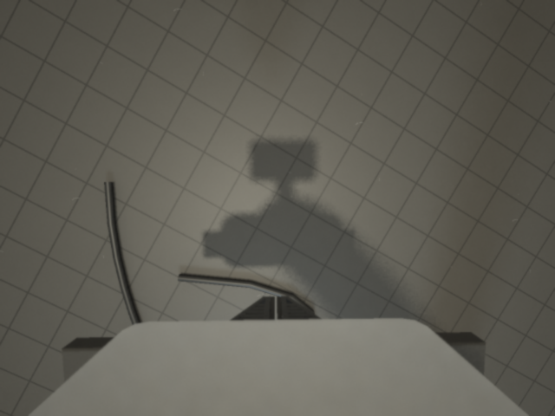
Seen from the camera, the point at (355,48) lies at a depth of 20 cm.
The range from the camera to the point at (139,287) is 20 cm.
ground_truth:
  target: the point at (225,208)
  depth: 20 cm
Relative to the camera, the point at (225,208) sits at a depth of 20 cm.
